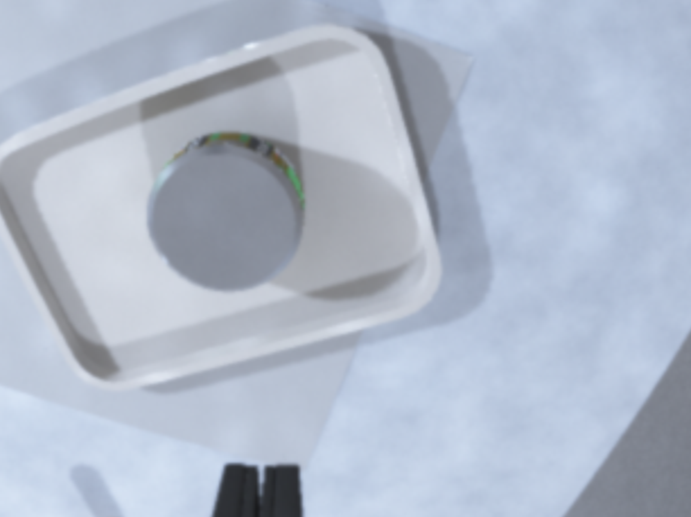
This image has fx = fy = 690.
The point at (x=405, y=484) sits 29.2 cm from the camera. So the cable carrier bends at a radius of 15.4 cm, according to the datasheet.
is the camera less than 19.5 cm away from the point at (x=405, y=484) no
